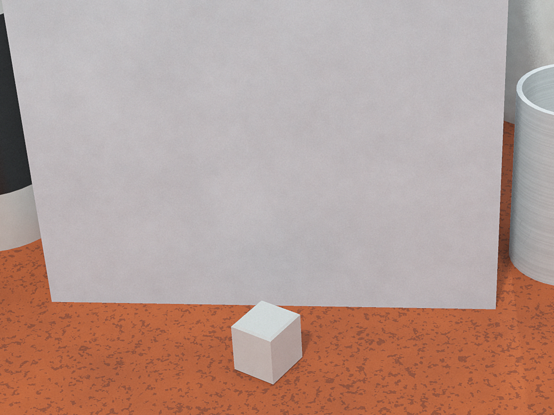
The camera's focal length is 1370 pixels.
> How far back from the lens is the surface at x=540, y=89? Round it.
0.8 metres.
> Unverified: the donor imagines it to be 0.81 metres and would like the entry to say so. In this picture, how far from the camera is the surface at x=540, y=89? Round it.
0.8 metres.
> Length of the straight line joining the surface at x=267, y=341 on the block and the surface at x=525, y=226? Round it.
0.18 metres.
